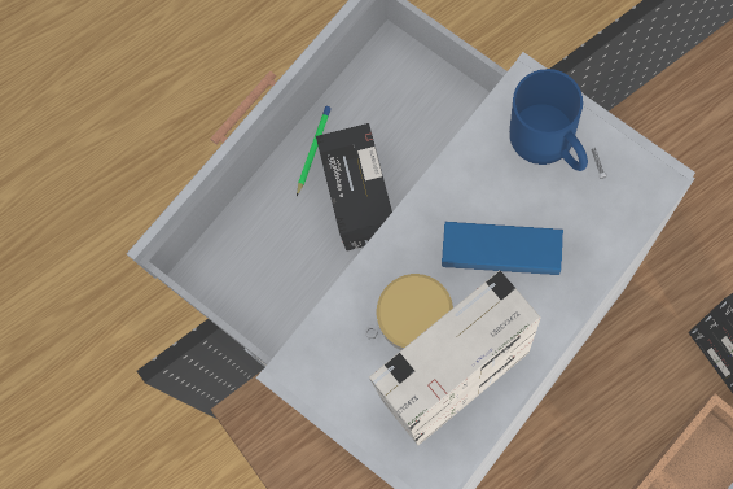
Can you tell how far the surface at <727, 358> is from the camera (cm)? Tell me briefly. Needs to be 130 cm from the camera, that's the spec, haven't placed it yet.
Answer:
The camera depth at the surface at <727, 358> is 169.4 cm.
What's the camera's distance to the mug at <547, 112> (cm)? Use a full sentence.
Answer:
Relative to the camera, the mug at <547, 112> sits at a depth of 130.8 cm.
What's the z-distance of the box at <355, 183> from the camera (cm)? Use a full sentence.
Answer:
The z-distance from the camera to the box at <355, 183> is 134.1 cm.
